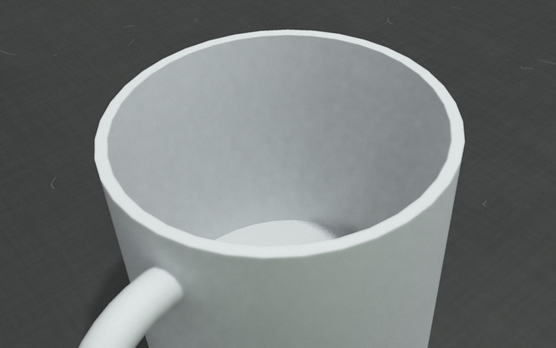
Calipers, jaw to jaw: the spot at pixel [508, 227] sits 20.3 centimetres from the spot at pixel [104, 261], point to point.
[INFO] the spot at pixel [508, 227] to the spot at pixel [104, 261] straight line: 20.3 centimetres
